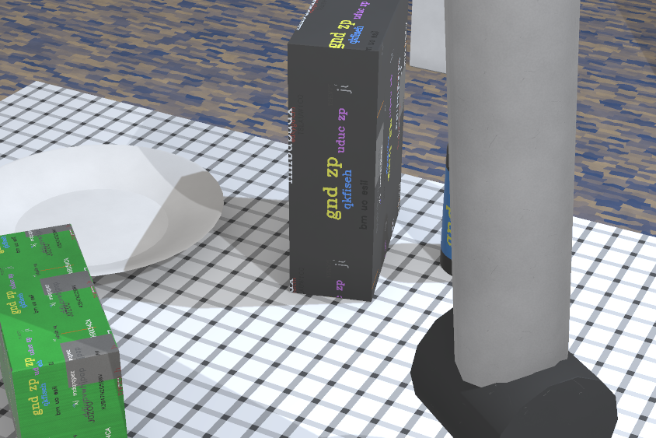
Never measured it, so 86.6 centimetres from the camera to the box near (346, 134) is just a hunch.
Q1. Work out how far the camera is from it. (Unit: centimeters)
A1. 94.5

